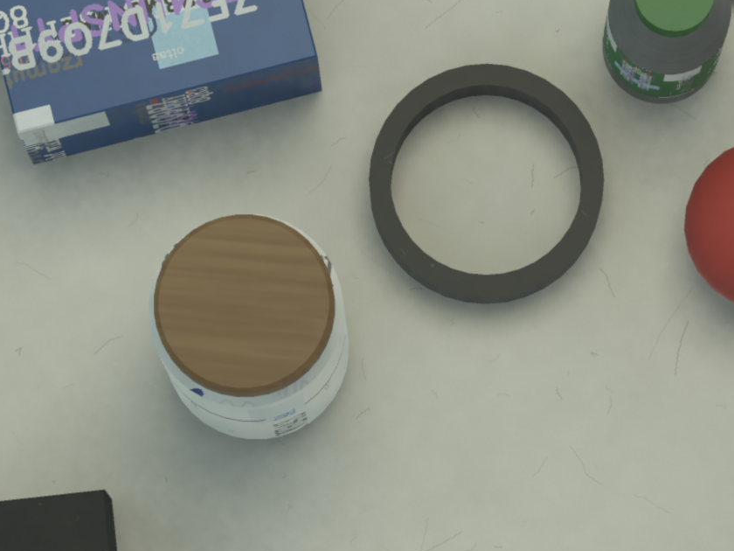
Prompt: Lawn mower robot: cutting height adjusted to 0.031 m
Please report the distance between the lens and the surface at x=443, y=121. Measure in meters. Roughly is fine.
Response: Its depth is about 1.9 m.

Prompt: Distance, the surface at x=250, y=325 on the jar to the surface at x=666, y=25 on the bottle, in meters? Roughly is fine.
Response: Just about 0.2 m.

